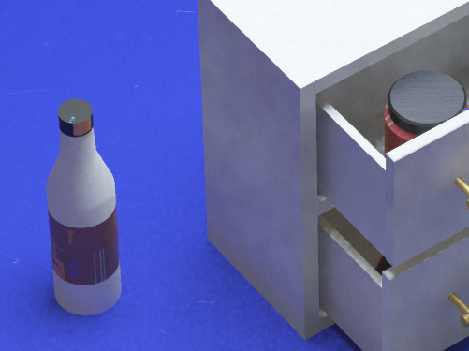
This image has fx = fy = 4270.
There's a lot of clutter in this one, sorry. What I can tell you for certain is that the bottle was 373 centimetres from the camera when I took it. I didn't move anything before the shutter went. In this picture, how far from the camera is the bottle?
373 centimetres
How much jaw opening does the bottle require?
6 centimetres
